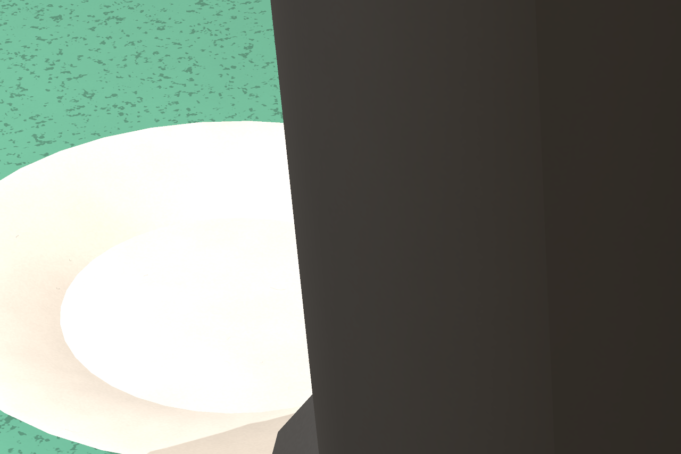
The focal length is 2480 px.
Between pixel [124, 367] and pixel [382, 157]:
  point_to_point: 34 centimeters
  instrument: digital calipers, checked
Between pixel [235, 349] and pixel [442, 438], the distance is 32.2 centimeters.
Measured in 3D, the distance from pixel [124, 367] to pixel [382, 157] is 34 centimeters.
